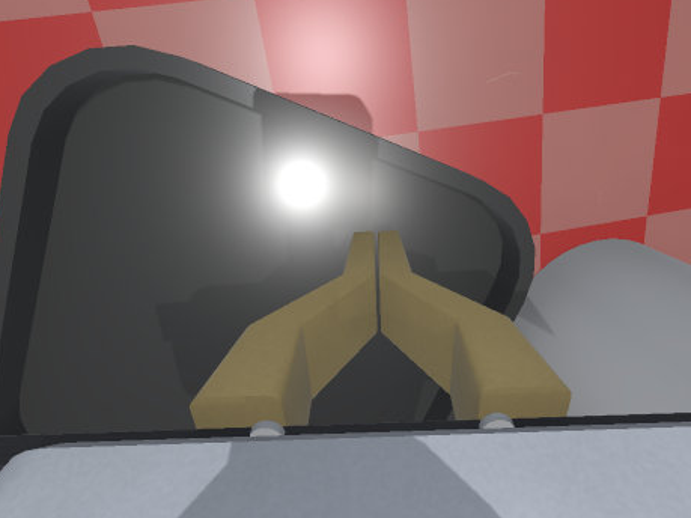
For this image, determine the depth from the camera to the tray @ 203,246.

136 millimetres.

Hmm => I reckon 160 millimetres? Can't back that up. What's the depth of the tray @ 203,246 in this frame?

136 millimetres.

